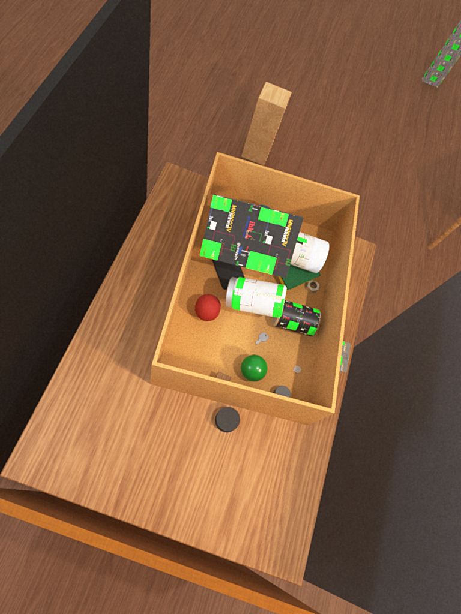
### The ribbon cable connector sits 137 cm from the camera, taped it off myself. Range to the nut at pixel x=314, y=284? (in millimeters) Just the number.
1254

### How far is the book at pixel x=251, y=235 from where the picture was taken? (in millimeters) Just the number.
1087

